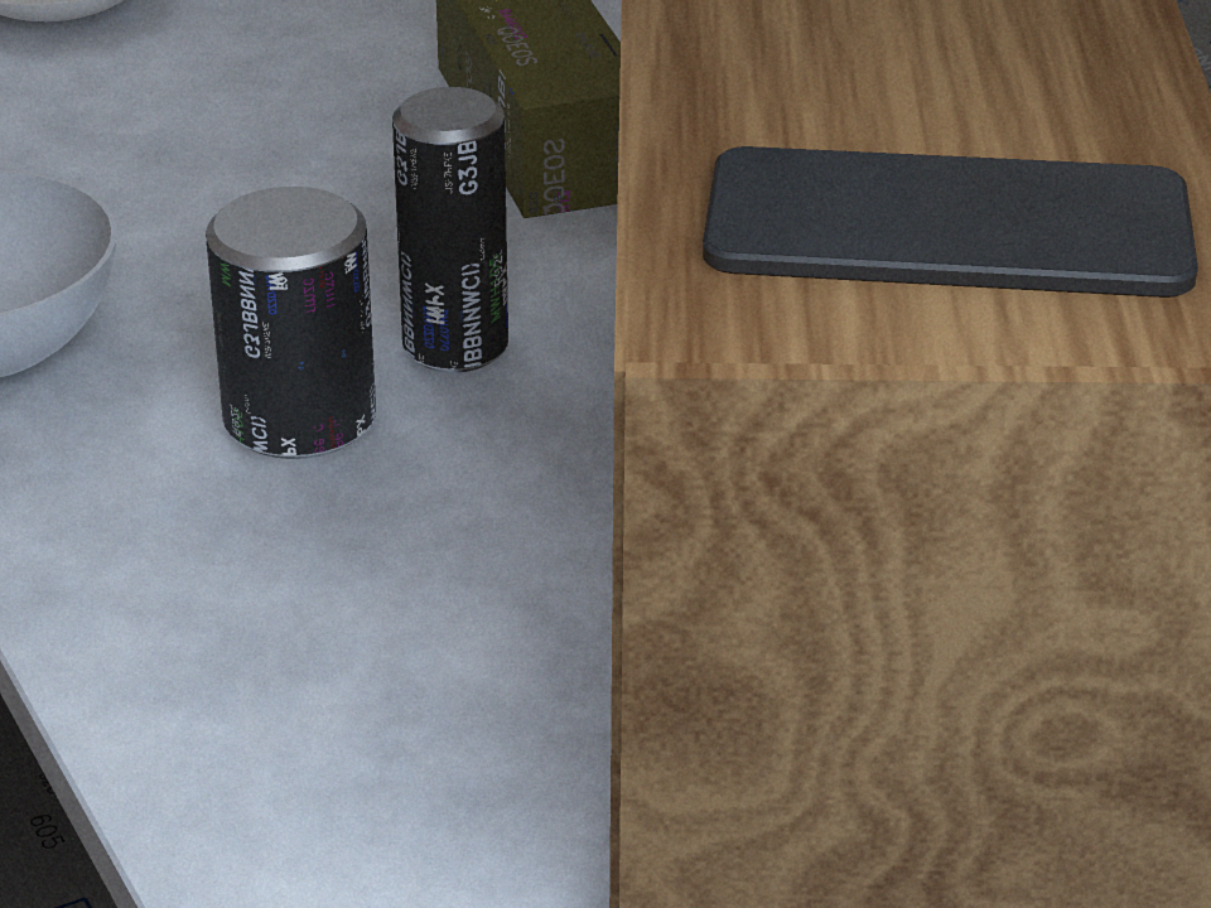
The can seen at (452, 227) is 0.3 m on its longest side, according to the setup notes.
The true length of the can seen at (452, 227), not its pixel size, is 0.3 m.
